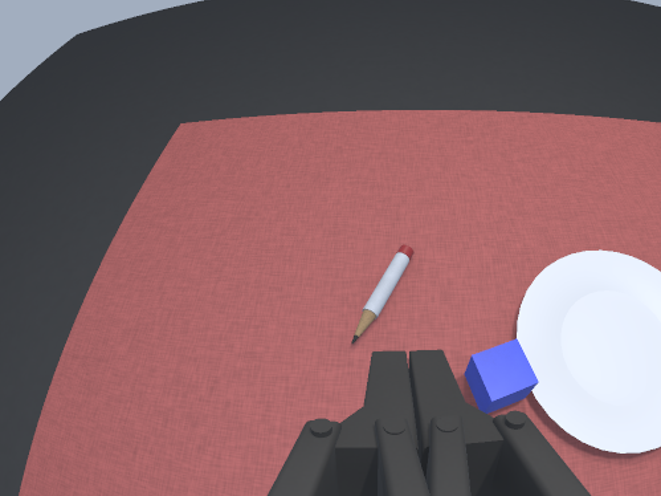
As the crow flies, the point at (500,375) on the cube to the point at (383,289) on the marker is 0.155 metres.
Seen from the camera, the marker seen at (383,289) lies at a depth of 0.427 metres.
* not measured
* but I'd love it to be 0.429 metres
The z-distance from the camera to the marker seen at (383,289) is 0.427 metres.
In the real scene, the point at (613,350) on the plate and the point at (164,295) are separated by 0.522 metres, point to point.
